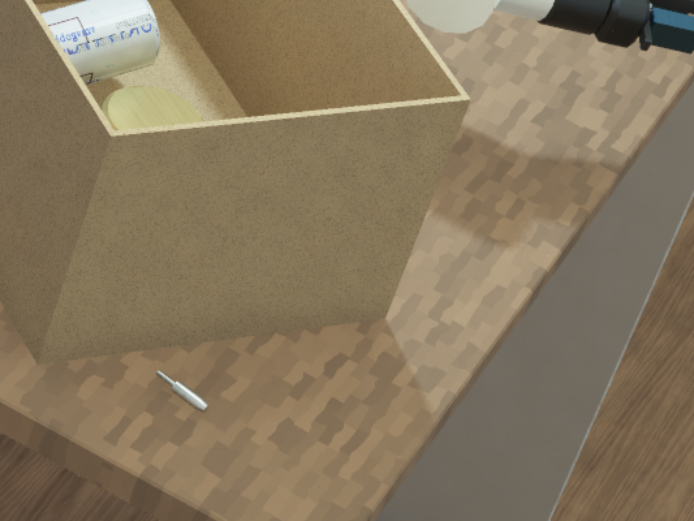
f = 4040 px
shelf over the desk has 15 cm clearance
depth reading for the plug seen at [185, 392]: 296 cm
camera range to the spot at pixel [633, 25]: 322 cm
